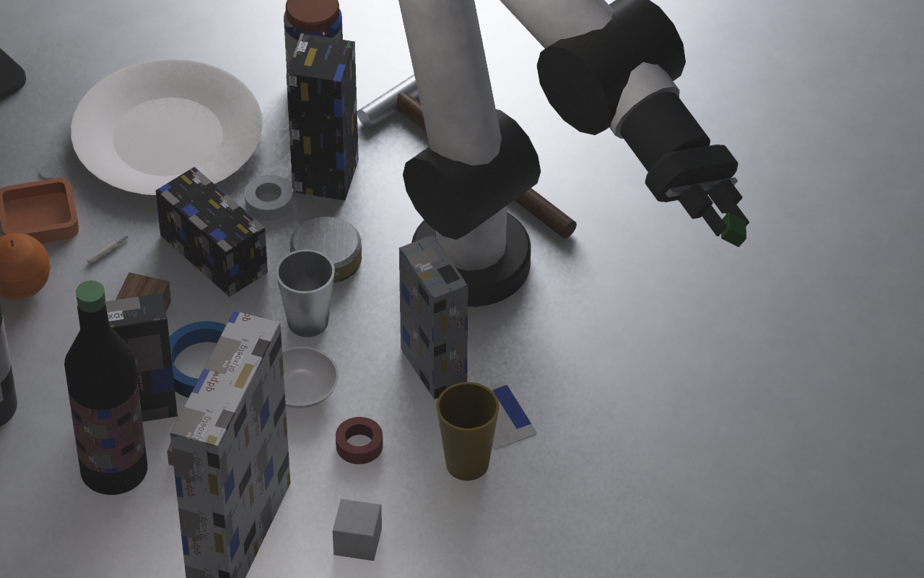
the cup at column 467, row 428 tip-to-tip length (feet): 0.4
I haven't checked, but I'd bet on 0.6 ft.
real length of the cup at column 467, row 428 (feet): 0.4
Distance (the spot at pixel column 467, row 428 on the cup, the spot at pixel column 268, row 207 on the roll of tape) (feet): 1.6
